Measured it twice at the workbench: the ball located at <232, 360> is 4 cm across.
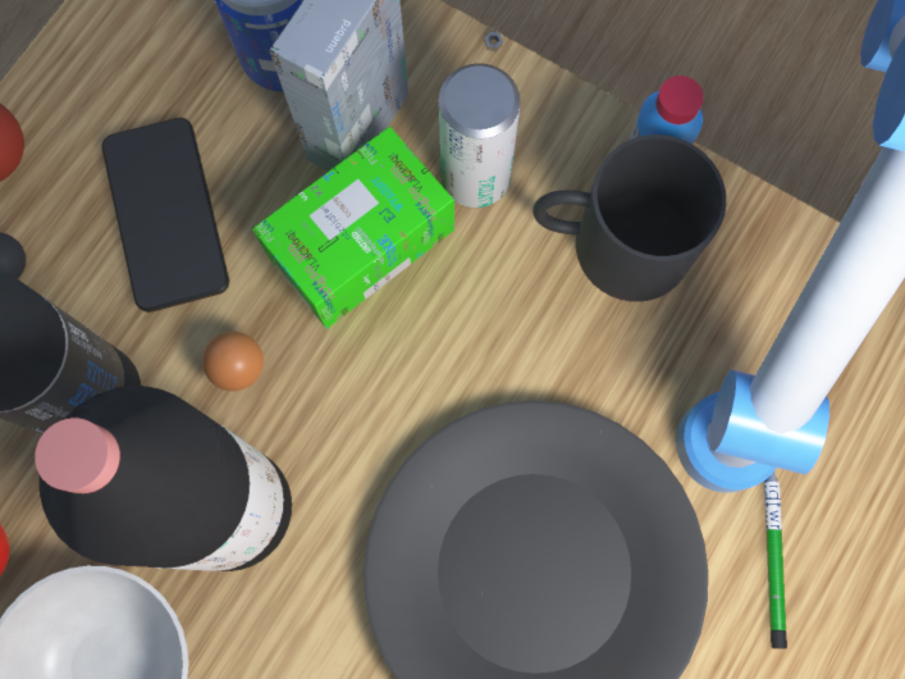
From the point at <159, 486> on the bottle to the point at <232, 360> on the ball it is 24 cm.
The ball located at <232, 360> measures 4 cm across.
